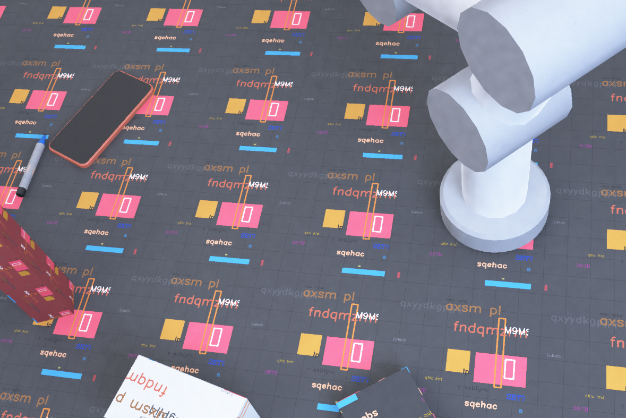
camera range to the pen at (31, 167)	1049 millimeters
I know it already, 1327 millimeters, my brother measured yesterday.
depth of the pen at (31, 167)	1327 millimeters
